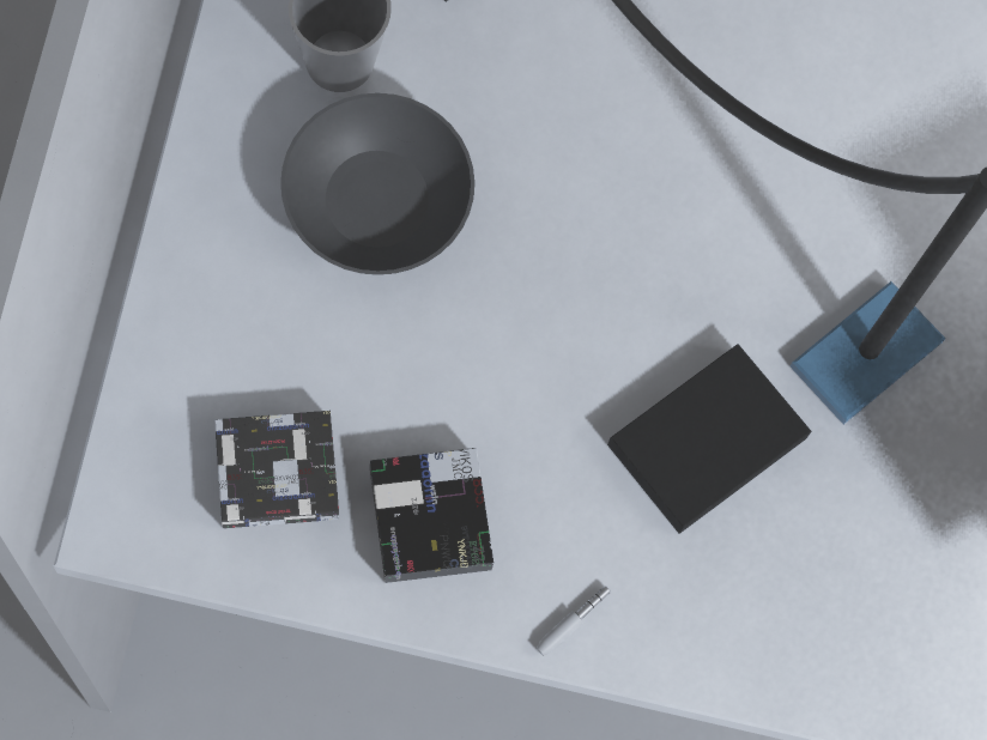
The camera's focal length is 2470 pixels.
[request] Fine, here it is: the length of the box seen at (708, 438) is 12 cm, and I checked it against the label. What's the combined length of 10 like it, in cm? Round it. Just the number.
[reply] 120
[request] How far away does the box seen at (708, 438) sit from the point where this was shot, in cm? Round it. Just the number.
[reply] 175
